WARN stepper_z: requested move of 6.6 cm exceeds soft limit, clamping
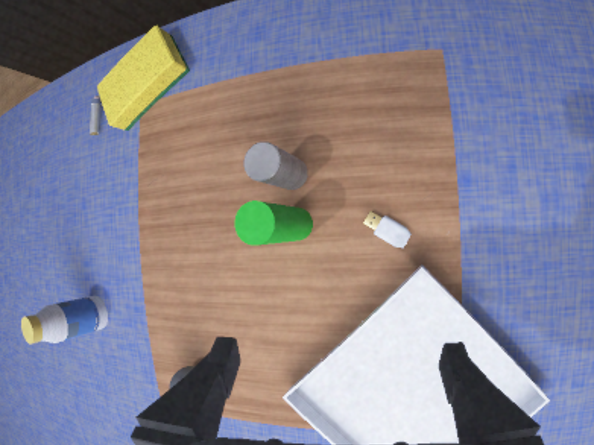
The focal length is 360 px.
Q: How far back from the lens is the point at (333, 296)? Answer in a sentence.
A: I'd estimate 30.7 cm.
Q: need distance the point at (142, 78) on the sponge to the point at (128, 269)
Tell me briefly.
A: ~21.5 cm
